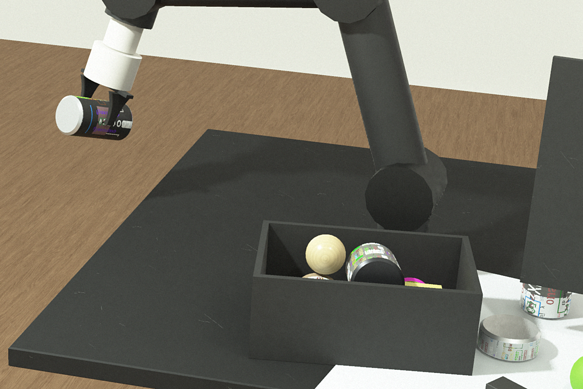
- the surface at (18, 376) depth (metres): 3
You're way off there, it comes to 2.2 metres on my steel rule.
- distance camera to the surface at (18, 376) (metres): 2.2
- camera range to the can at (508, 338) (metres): 1.1
